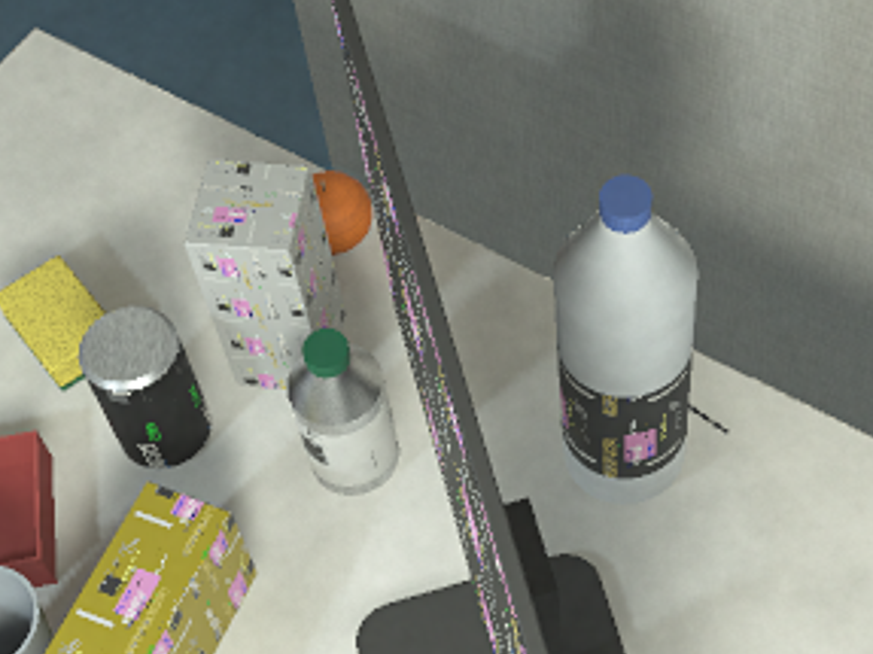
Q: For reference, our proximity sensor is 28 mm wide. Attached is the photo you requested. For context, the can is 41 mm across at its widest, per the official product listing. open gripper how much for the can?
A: 41 mm.
